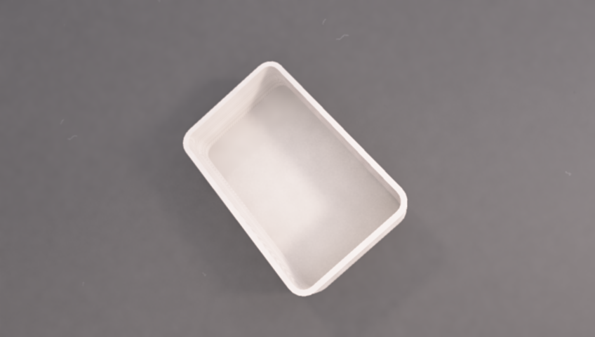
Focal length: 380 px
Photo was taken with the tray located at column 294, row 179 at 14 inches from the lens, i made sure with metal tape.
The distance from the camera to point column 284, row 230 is 13.6 inches.
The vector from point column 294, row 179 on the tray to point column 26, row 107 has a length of 14 inches.
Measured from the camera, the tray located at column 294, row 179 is 14 inches away.
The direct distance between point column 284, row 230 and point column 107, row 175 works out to 8.3 inches.
